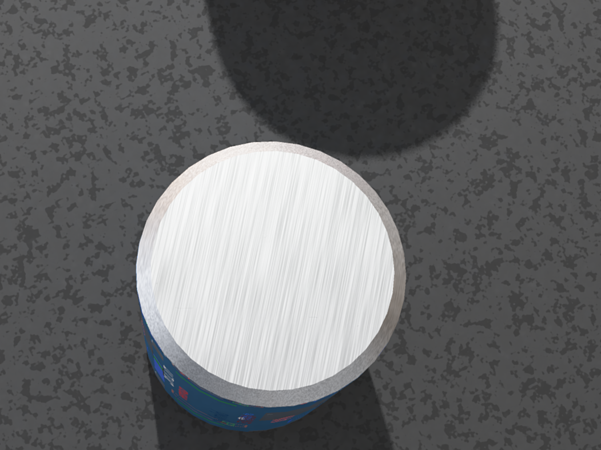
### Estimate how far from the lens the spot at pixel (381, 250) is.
33.6 cm

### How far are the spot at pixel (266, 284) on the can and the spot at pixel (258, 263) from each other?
0.6 cm

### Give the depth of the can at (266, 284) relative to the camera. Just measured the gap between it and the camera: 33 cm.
33 cm

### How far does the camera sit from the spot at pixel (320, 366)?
32.6 cm

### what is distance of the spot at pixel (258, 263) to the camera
33.1 cm

